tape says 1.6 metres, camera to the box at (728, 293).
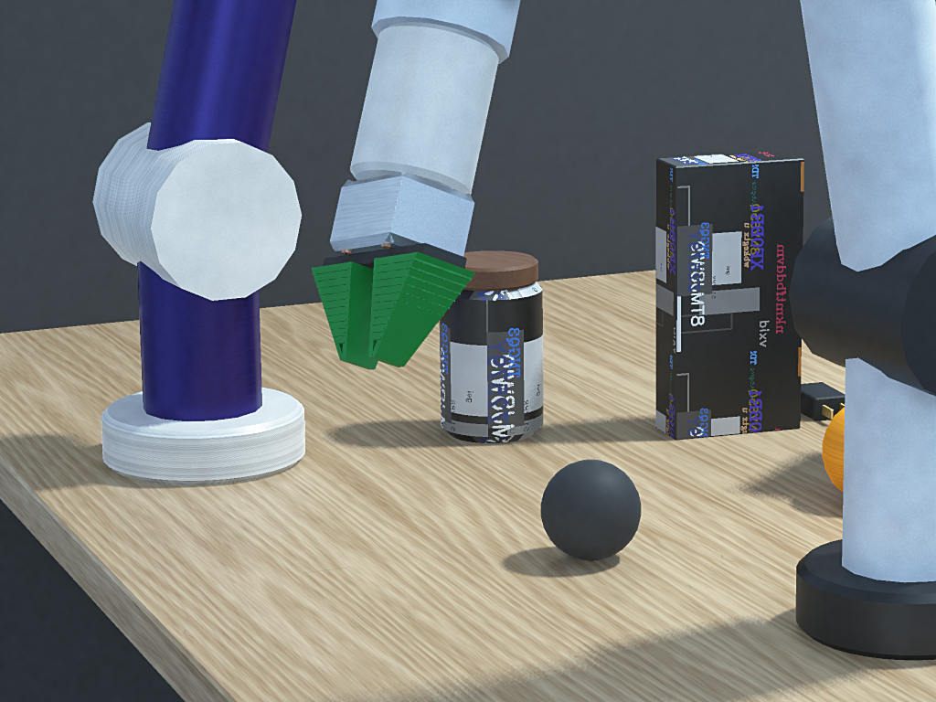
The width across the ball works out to 0.05 metres.
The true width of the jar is 0.06 metres.
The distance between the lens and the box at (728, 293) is 1.6 metres.
